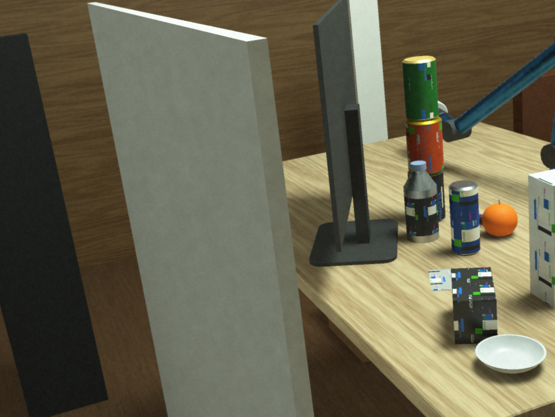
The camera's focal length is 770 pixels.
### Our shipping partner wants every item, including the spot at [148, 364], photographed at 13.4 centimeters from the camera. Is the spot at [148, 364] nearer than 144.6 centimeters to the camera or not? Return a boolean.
False

